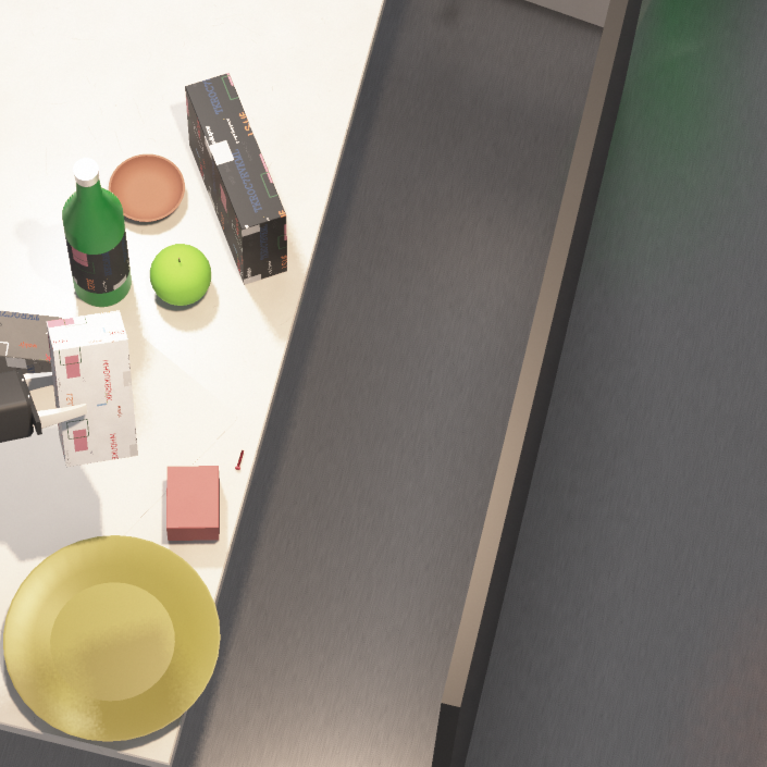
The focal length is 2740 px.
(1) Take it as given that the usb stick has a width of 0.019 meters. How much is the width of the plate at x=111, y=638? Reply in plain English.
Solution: Just about 0.26 meters.
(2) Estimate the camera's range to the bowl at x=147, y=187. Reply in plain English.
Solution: 3.6 meters, roughly.
